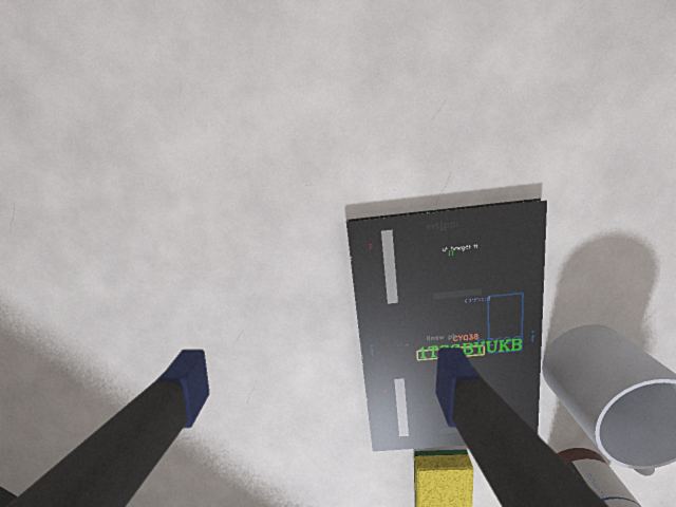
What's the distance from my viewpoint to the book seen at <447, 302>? Around 34.2 cm.
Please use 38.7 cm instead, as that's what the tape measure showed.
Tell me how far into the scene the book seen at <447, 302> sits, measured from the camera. The stated value is 38.7 cm.
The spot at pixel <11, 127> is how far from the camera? The depth is 36.5 cm.
